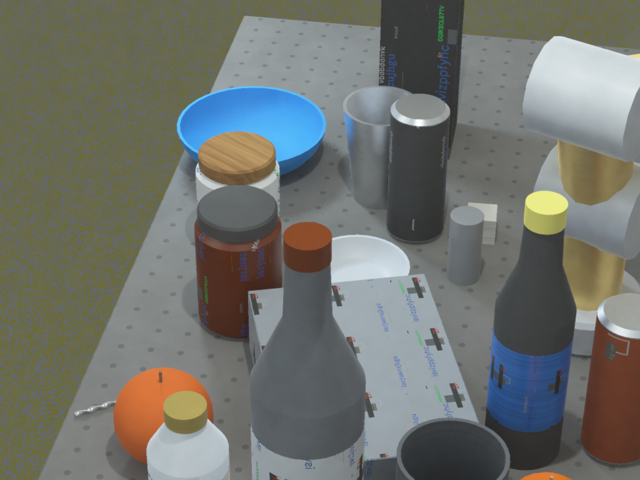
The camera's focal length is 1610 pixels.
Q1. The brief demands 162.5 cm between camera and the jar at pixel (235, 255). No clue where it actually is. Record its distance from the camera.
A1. 132 cm.

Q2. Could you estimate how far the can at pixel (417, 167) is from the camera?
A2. 143.9 cm.

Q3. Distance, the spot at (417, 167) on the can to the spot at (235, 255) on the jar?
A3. 21 cm.

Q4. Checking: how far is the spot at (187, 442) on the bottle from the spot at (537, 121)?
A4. 36.6 cm.

